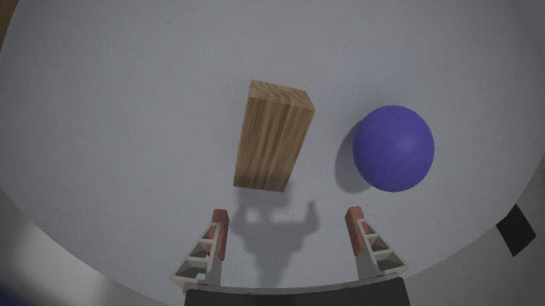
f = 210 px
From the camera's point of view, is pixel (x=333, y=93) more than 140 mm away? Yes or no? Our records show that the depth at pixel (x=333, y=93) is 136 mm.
no

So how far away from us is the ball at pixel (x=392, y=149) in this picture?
roughly 104 mm

